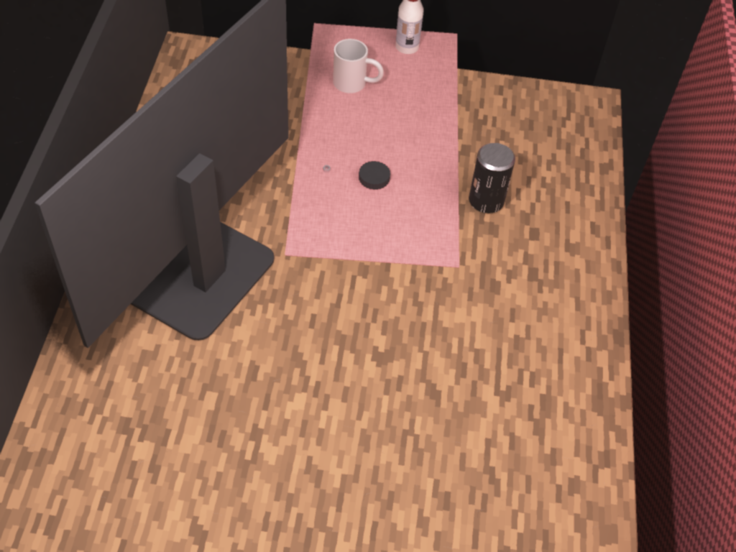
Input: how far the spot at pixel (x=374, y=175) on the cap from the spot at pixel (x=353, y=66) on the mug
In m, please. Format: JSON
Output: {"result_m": 0.24}
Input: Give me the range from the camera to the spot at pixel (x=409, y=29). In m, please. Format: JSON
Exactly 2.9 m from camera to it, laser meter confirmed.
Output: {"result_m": 2.9}
